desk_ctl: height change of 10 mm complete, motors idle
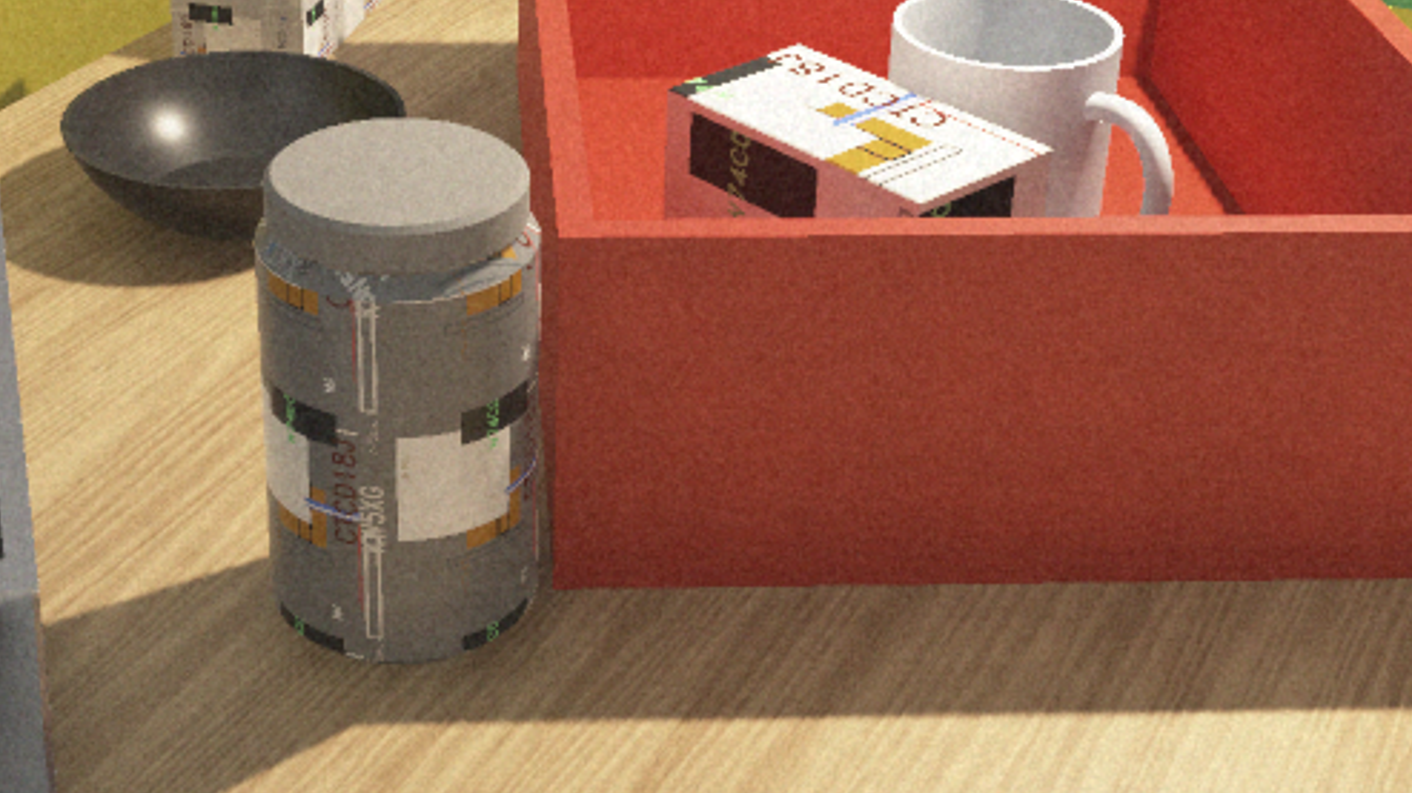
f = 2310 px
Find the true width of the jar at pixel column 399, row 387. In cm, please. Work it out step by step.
Distance ≈ 64.2 cm
Opposite edges: (262, 390), (537, 390)
Size in pixels = 537 − 262 = 275 px
Actual size = distance × size in pixels / focal length = 64.2 × 275 / 2310 = 7.6 cm
